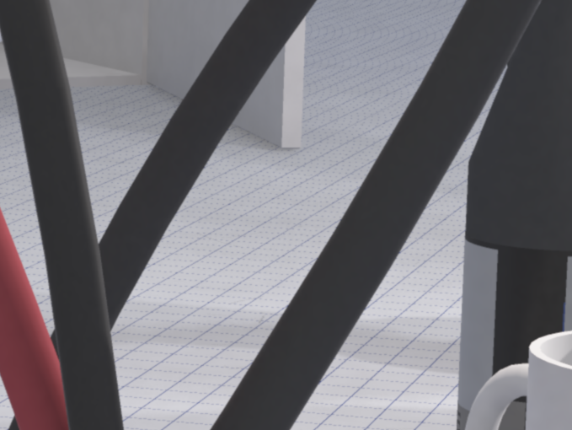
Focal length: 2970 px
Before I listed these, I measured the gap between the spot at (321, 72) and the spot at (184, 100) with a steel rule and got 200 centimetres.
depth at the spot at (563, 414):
86.5 centimetres
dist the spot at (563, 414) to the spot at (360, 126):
140.8 centimetres
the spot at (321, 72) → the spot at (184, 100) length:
200 centimetres
